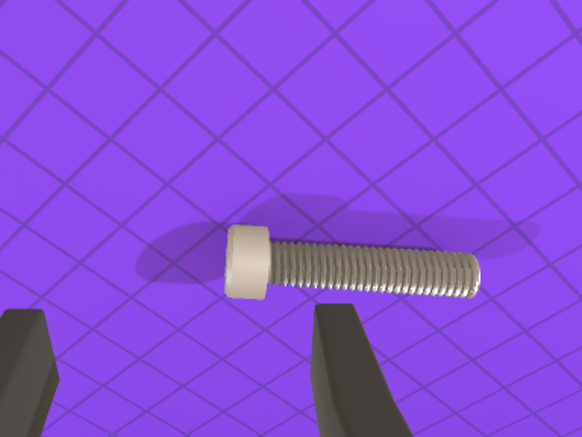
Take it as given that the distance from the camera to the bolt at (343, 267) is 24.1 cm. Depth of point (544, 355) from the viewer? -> ~31.5 cm.
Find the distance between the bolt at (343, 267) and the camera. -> 24.1 cm.
